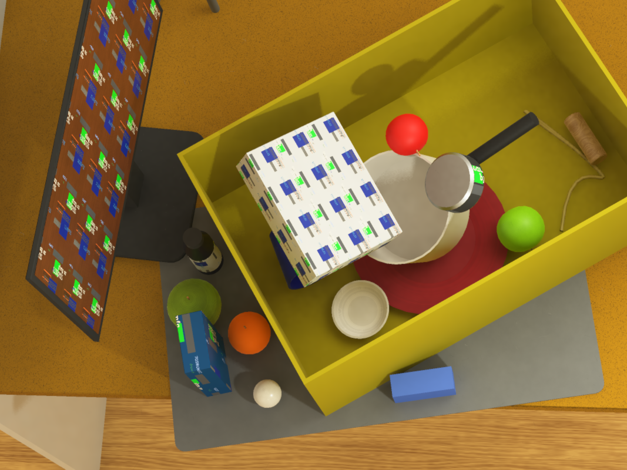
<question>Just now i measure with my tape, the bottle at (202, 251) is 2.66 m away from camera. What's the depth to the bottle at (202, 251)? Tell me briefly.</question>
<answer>2.66 m.</answer>
